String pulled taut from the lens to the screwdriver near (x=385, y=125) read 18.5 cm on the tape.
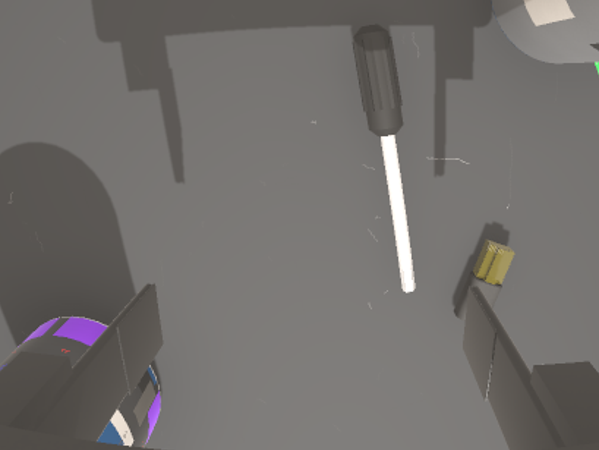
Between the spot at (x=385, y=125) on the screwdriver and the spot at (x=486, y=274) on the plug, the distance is 7.3 cm.
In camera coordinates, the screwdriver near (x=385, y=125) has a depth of 18.5 cm.
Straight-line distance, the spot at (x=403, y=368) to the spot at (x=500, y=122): 11.5 cm.
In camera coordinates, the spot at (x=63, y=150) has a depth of 20.8 cm.
